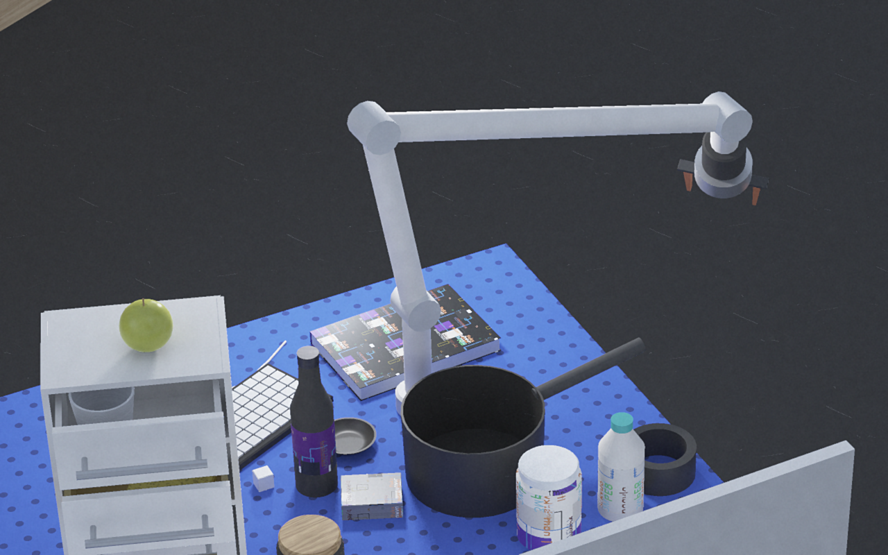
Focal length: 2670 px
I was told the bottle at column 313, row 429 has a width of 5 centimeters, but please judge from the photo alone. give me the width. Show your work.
Depth ≈ 366.4 cm
Edge pixels: (290, 423), (334, 420)
Apparent size = √((334 − 290)² + (423 − 420)²) = 44 px
Real size = depth × apparent size ÷ focal length = 366.4 × 44 ÷ 2670 = 6.0 cm
